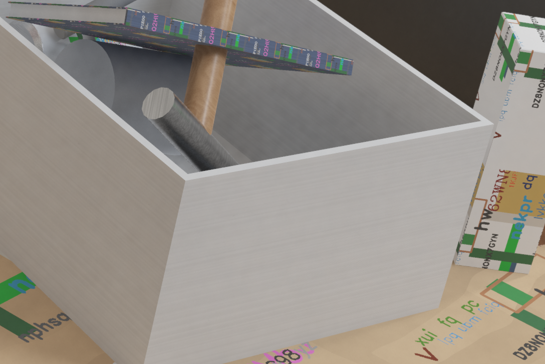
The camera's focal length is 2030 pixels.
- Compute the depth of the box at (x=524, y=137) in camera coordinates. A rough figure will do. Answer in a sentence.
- The camera sees the box at (x=524, y=137) at a depth of 5 ft.
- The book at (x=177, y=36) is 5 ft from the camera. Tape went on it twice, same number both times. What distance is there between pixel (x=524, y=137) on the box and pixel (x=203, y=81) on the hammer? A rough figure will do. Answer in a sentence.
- The 3D distance between pixel (x=524, y=137) on the box and pixel (x=203, y=81) on the hammer comes to 1 ft.
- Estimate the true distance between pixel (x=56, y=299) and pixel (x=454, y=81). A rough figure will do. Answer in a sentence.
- A string stretched from pixel (x=56, y=299) to pixel (x=454, y=81) would measure 2 ft.
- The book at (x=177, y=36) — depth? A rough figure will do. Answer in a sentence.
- The depth of the book at (x=177, y=36) is 5 ft.
